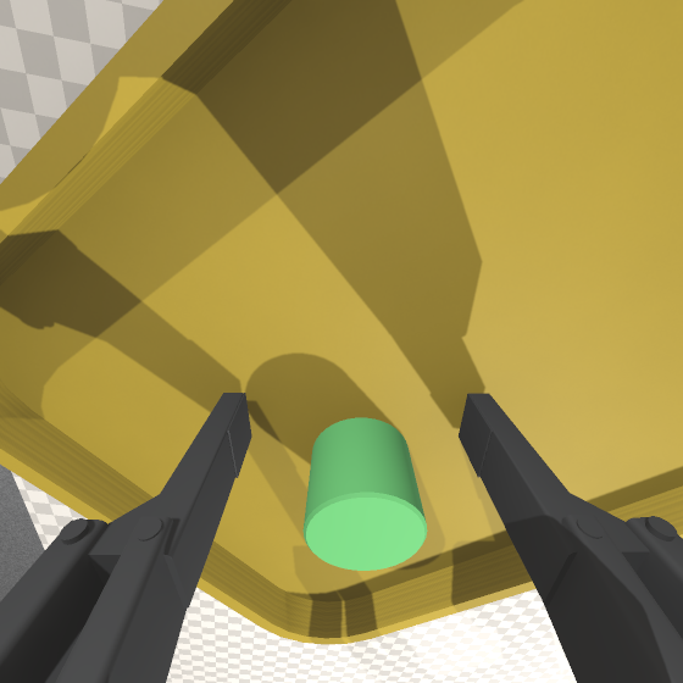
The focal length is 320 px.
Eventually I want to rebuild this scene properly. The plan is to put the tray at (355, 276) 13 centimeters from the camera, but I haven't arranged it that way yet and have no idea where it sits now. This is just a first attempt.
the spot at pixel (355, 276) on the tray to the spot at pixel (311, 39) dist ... 6 centimeters
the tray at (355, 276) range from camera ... 10 centimeters
